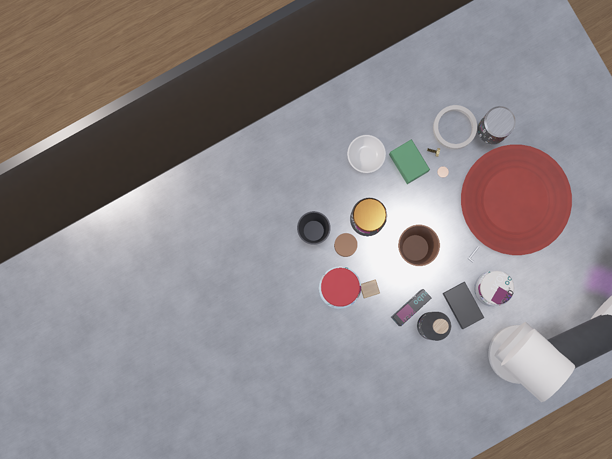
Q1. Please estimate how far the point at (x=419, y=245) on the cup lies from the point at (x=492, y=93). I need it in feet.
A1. about 1.2 ft

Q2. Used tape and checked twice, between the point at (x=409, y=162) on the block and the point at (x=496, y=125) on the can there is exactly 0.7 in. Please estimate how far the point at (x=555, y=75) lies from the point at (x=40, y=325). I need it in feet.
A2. about 4.1 ft

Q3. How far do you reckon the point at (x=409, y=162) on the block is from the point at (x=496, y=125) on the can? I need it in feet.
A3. Roughly 0.7 ft. The 0.7 in figure must have the wrong number or unit.

